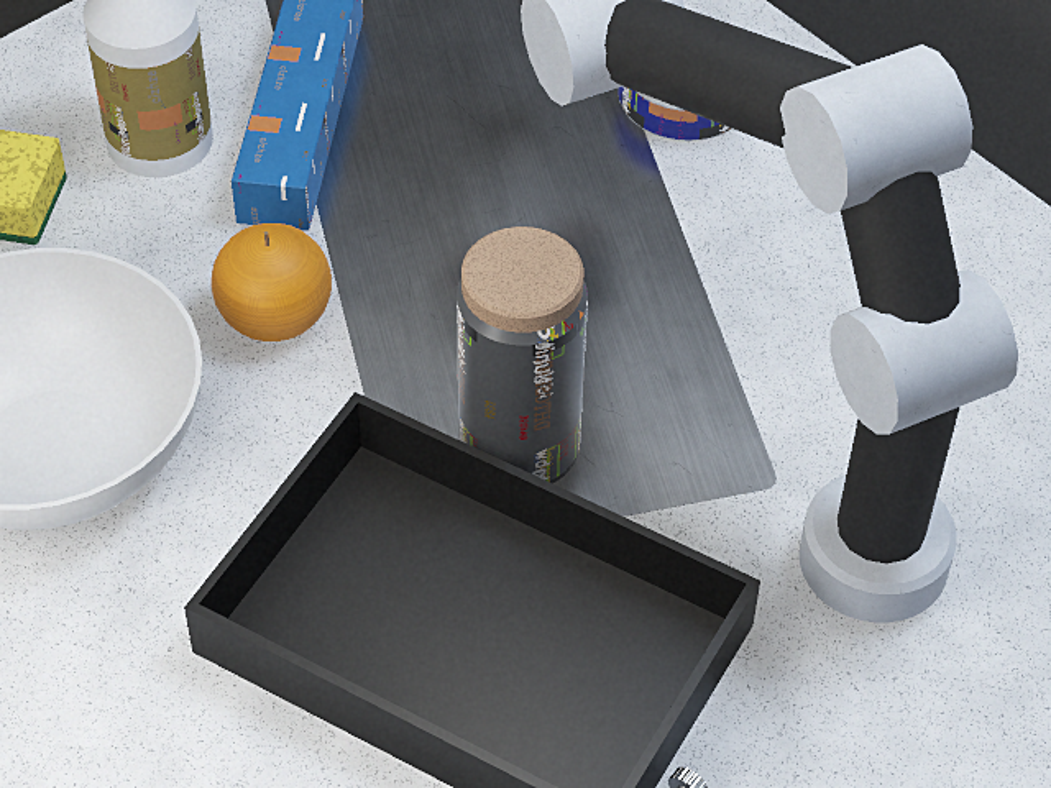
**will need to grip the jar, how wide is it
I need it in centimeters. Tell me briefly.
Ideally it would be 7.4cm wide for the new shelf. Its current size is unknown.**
About 6.5cm.

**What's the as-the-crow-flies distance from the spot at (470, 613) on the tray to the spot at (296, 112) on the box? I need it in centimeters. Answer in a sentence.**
The distance is about 35.8cm.

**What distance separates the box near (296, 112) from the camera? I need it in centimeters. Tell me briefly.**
139cm.

